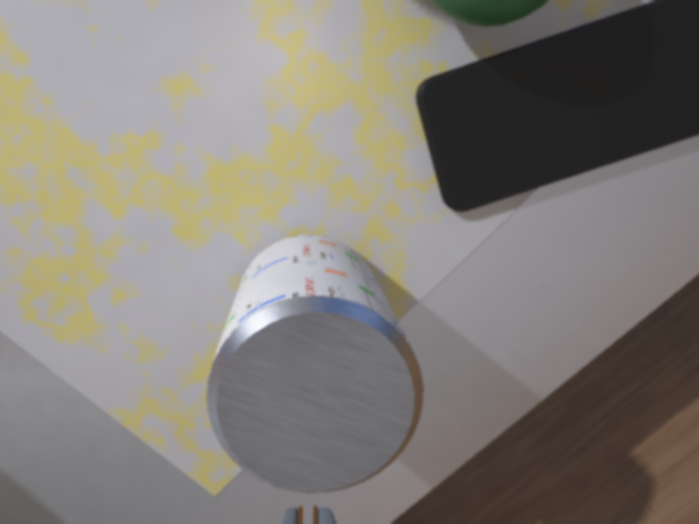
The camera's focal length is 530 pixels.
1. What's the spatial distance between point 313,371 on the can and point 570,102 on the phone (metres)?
0.19 m
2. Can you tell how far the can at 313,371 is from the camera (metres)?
0.17 m
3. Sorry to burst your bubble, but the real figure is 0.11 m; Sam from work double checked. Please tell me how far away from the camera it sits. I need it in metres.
0.11 m
